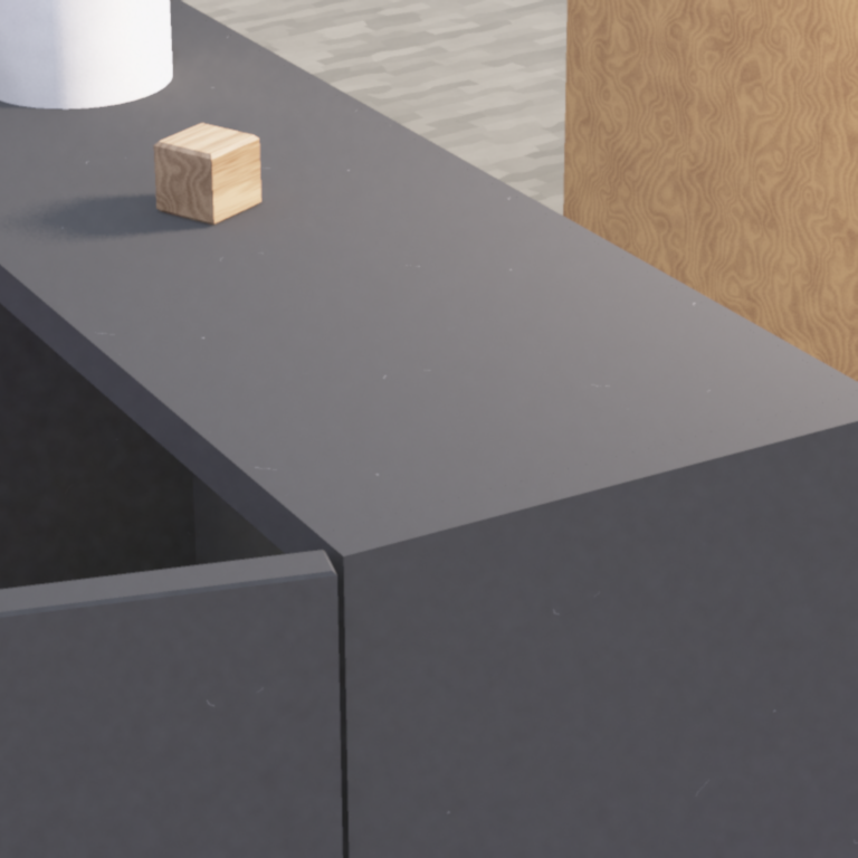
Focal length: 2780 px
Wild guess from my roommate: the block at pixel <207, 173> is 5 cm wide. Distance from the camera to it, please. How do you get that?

Physical size: about 3.6 cm
Opposite edges: (156, 175), (259, 172)
Size in the image = sqrt((259 - 156)^2 + (175 - 172)^2) = 103 px
Depth = focal length * physical size / size in the image = 2780 * 3.6 / 103 = 97.2 cm
